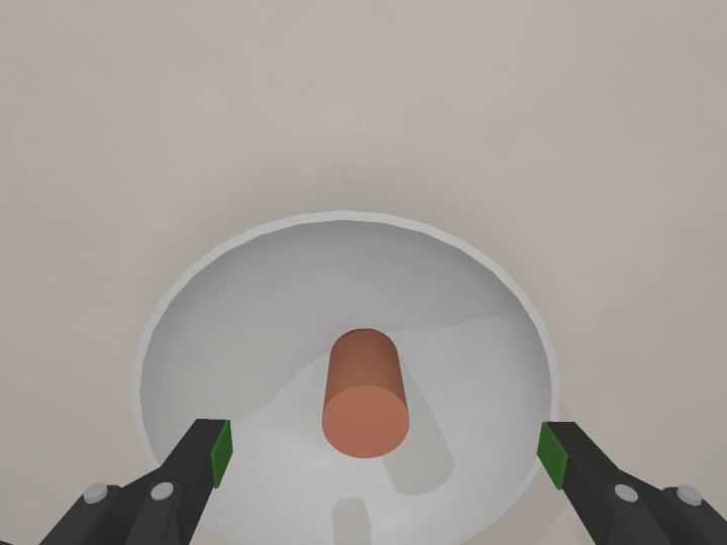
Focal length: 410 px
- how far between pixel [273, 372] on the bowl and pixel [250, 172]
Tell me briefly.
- About 9 cm.
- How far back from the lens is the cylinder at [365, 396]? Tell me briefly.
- 14.1 cm, roughly.
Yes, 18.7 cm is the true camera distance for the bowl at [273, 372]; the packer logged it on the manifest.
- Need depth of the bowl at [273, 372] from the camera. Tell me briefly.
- 18.7 cm, as you mentioned.
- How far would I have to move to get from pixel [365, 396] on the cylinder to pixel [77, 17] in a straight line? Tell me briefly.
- It comes to 16.8 cm.
